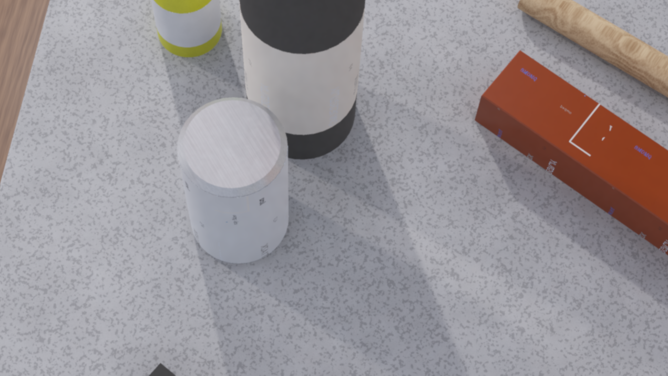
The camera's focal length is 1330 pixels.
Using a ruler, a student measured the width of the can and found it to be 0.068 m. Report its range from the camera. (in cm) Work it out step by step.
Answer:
True size = 6.8 cm (as stated)
Edge pixels: (183, 184), (287, 176)
Apparent size = √((287 − 183)² + (184 − 176)²) = 104 px
Distance from the camera = focal length × true size / apparent size = 1330 × 6.8 / 104 = 87.0 cm
